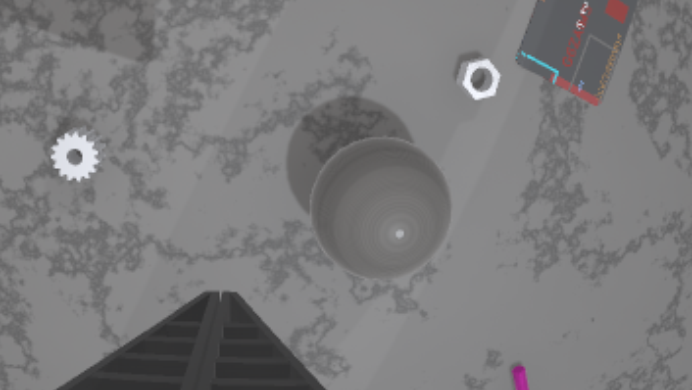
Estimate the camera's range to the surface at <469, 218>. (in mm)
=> 268 mm
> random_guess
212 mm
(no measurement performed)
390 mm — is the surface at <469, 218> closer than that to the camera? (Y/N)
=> Y
